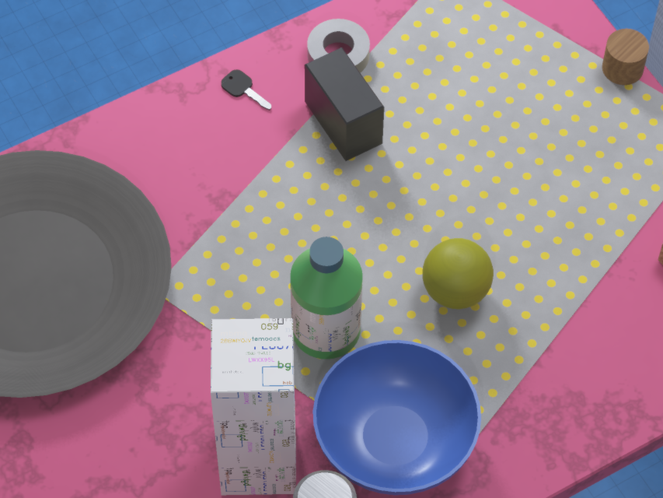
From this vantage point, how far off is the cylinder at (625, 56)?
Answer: Around 1.99 m.
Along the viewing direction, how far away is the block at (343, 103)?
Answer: Around 1.93 m.
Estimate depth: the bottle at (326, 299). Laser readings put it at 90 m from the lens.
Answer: I think there's been a mix-up: it looks like 1.77 m, not 90 m.
